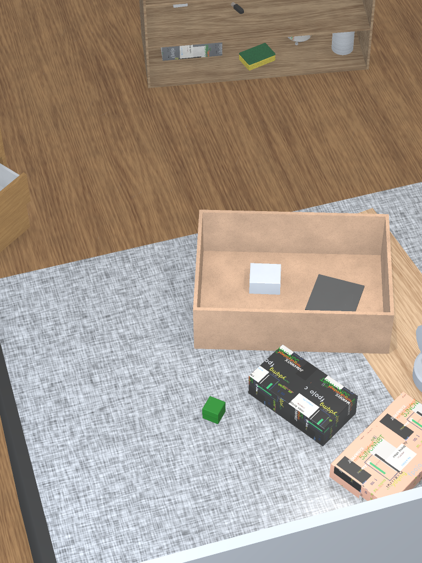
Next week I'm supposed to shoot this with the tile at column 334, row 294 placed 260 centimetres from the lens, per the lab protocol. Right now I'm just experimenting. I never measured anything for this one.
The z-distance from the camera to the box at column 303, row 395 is 264 centimetres.
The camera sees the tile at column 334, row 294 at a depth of 286 centimetres.
